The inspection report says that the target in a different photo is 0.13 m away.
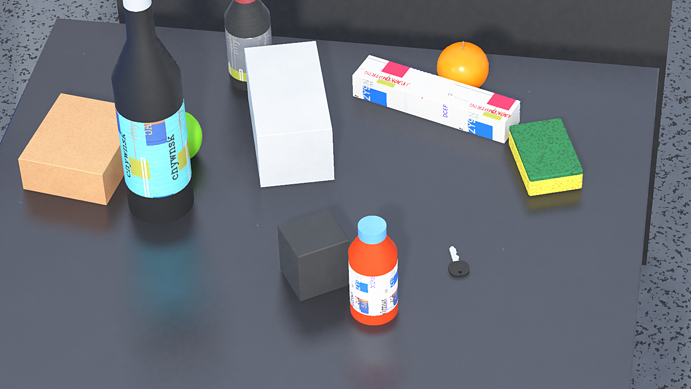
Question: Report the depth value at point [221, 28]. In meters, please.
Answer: 2.9 m

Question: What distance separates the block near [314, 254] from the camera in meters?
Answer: 2.2 m

